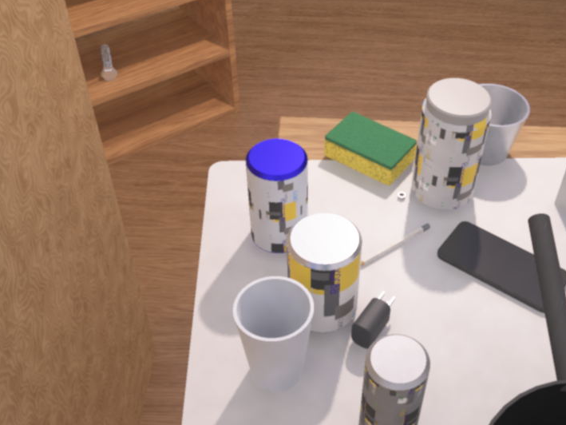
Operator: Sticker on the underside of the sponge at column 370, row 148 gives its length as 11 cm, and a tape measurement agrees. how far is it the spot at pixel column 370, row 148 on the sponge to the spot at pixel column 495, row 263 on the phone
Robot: Roughly 21.9 cm.
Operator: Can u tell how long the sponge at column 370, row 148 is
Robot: 11 cm.
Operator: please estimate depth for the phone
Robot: Roughly 82.6 cm.
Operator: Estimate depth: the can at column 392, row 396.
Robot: Roughly 57.1 cm.
